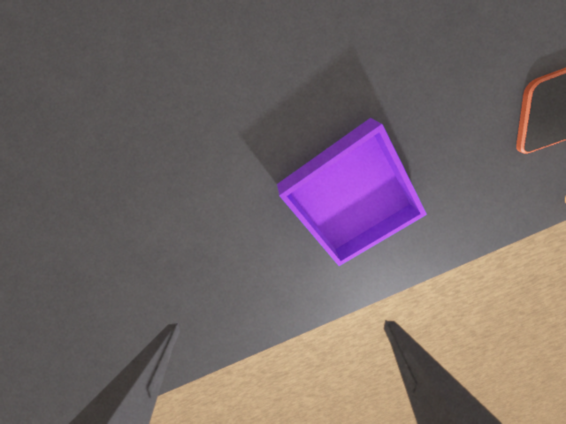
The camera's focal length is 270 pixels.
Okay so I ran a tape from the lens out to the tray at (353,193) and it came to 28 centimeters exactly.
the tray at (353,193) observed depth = 28 centimeters
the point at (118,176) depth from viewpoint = 24.5 centimeters
